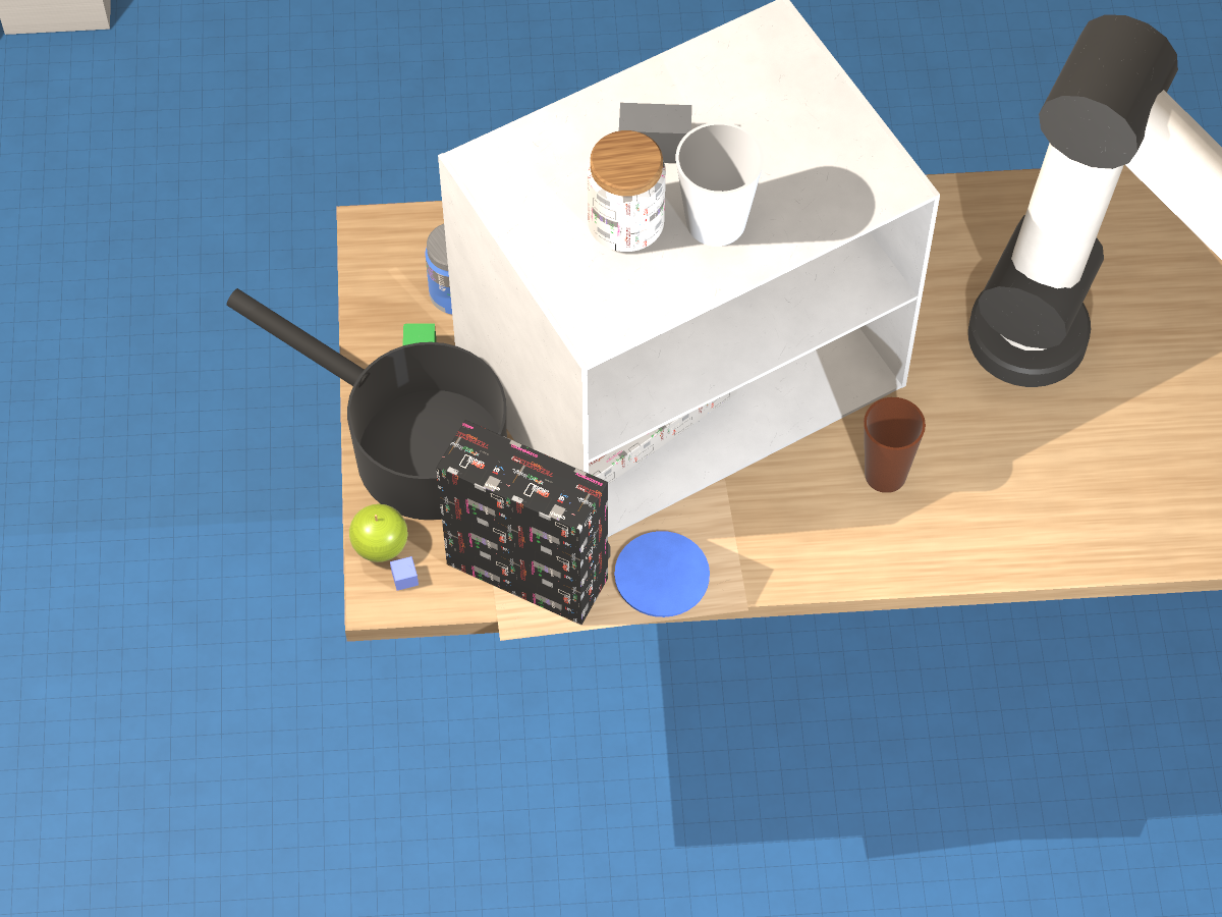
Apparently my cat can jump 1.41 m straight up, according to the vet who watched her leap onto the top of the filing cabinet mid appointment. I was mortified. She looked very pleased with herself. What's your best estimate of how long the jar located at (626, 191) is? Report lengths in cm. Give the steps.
Depth: about 267.6 cm
Endpoints: (626, 130), (626, 251)
Span in the image = 251 - 130 = 121 px
Focal length: about 2760 px
Physical span = depth * span in the image / focal length = 267.6 * 121 / 2760 = 11.7 cm
